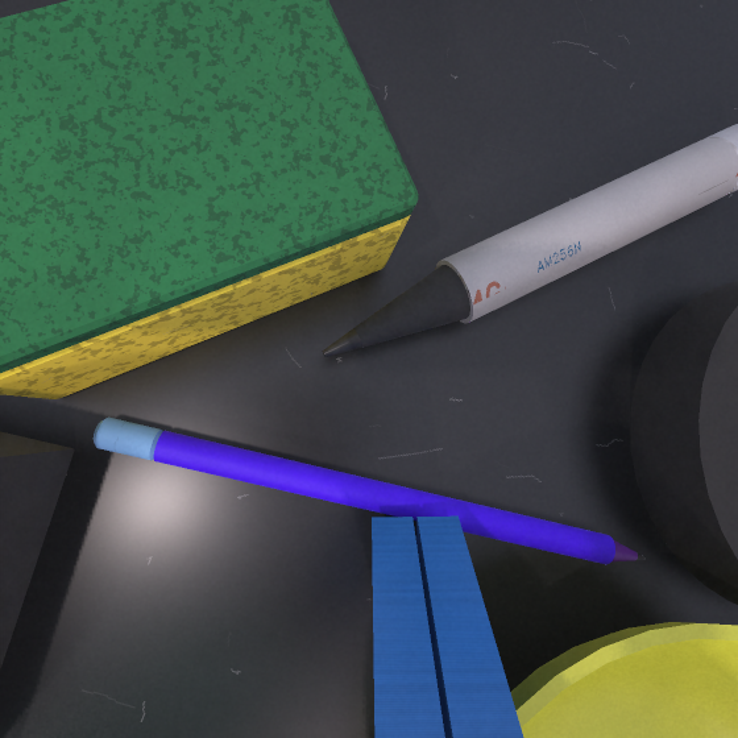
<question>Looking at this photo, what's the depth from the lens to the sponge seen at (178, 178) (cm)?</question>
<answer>8.5cm.</answer>
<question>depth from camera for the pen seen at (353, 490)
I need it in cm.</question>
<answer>11.4cm.</answer>
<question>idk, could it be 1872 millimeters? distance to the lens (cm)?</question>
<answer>11.4cm.</answer>
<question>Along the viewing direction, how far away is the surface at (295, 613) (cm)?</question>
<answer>11.6cm.</answer>
